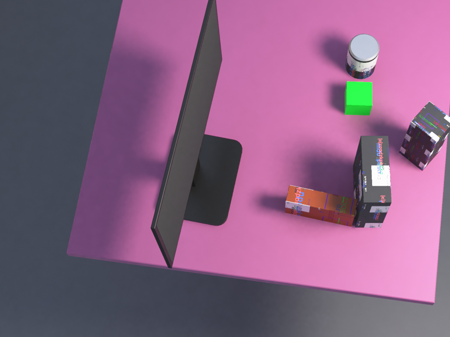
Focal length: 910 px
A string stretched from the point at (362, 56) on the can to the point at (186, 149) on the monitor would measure 55 centimetres.
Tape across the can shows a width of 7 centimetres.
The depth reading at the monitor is 181 centimetres.
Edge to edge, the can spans 7 centimetres.
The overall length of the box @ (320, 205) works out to 15 centimetres.
